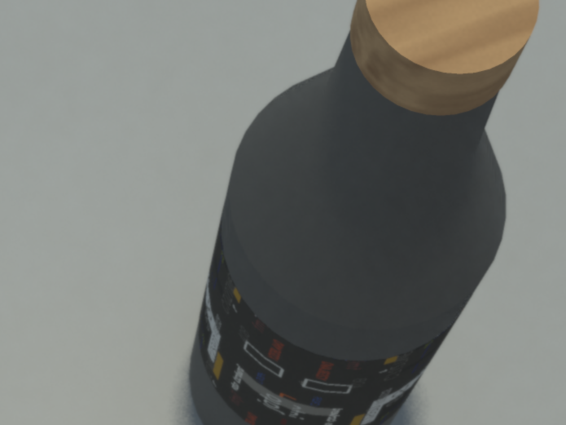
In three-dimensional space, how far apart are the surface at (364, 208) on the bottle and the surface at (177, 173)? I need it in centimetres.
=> 19.1 cm
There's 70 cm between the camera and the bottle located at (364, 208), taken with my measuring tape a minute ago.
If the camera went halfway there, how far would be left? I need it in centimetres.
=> 35 cm
